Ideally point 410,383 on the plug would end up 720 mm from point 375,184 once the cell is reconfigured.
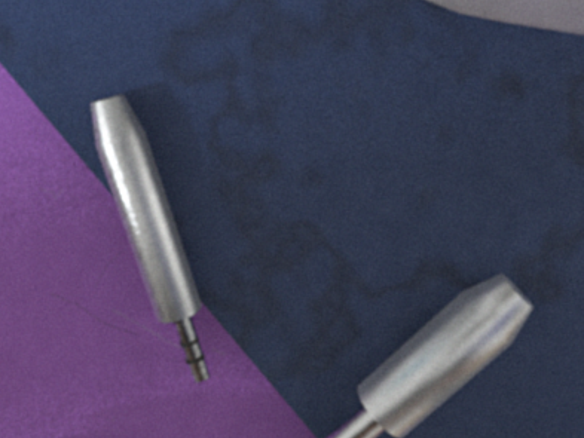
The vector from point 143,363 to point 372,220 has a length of 53 mm.
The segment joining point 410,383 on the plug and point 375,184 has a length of 35 mm.
